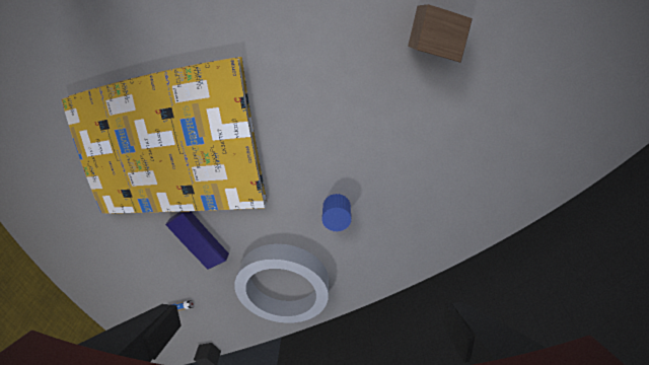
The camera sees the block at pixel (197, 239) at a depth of 0.32 m.
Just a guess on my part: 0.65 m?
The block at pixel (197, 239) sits 0.32 m from the camera.
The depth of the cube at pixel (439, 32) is 0.2 m.
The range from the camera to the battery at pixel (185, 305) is 0.38 m.
